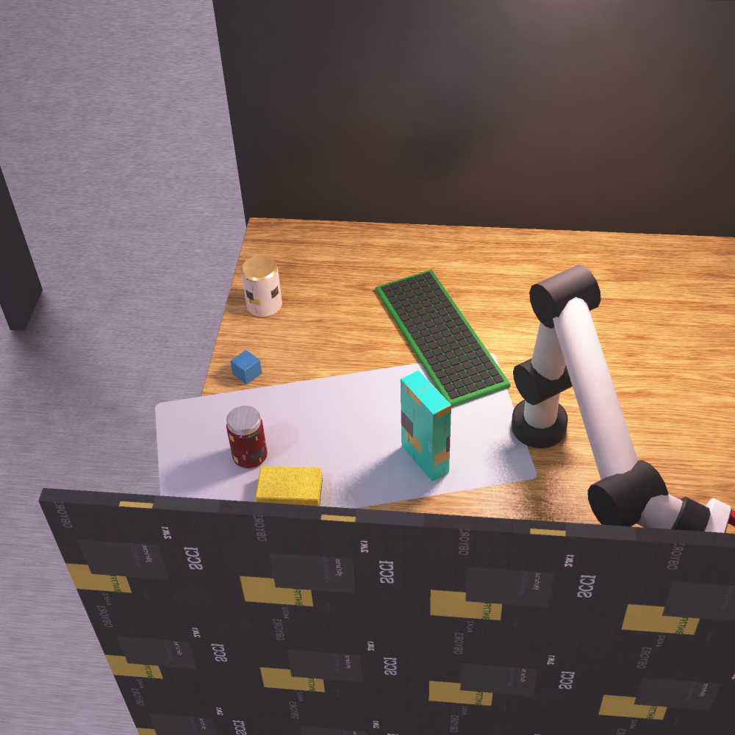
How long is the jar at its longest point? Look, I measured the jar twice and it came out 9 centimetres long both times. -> 9 centimetres.
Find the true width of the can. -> Approximately 6 centimetres.
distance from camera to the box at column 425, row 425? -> Approximately 147 centimetres.
